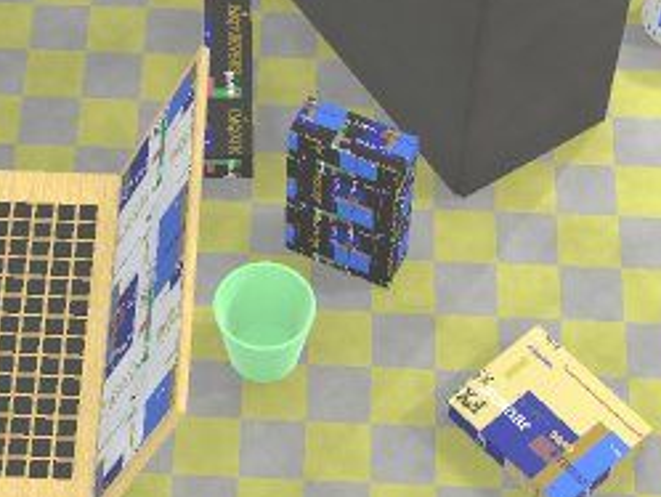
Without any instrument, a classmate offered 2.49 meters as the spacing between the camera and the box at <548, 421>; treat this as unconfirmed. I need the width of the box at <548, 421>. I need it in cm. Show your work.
Depth ≈ 188.6 cm
Endpoints: (491, 363), (606, 477)
Apparent size = sqrt((606 - 491)^2 + (477 - 363)^2) = 162 px
Focal length ≈ 2330 px
Actual size = depth * apparent size / focal length = 188.6 * 162 / 2330 = 13.1 cm
